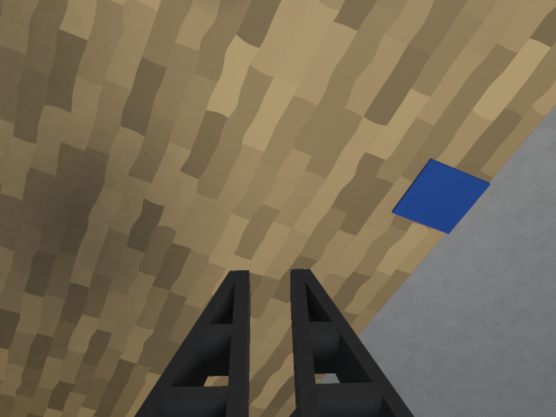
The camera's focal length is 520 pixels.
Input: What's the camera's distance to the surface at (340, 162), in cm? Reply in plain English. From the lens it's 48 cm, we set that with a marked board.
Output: 48 cm.
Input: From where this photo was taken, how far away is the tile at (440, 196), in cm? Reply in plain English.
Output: 50 cm from the camera.
